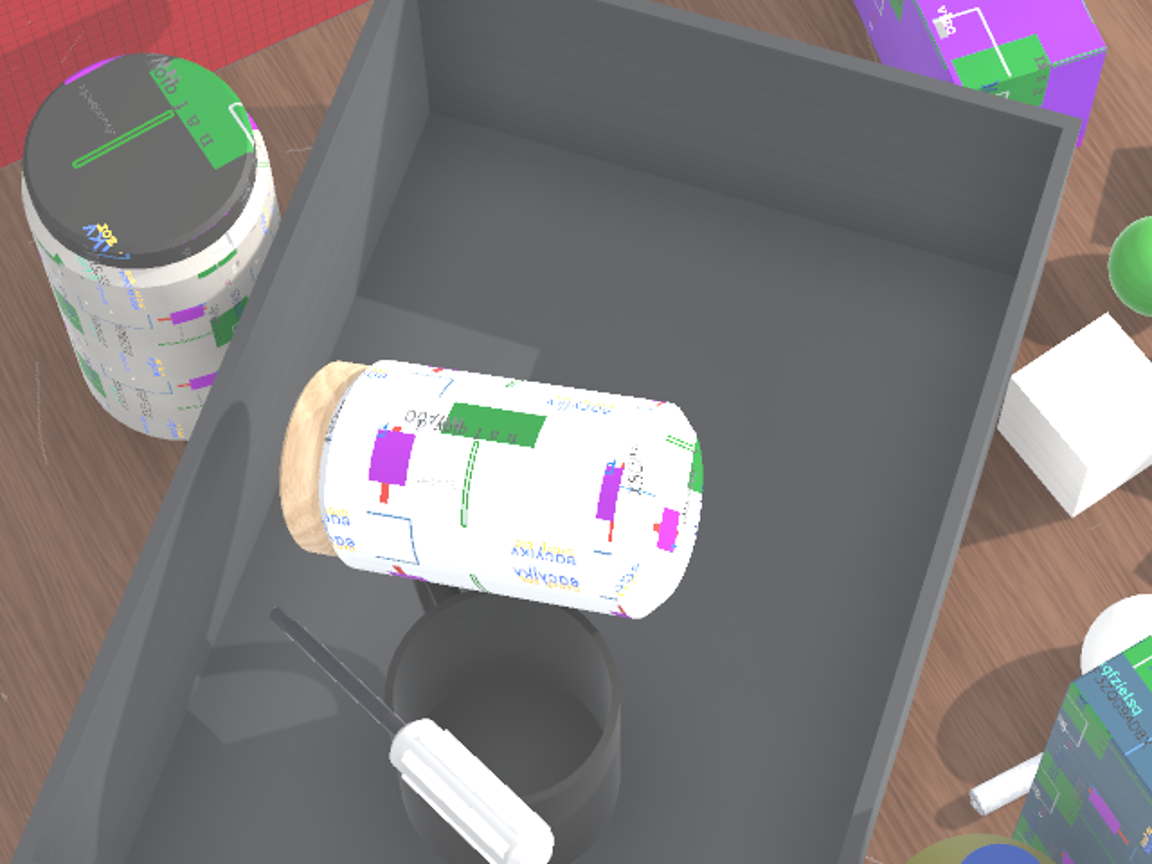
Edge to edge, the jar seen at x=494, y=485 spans 7.2 cm.
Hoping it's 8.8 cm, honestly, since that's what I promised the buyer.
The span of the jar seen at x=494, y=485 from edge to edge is 7.2 cm.
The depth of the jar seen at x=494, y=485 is 102.3 cm.
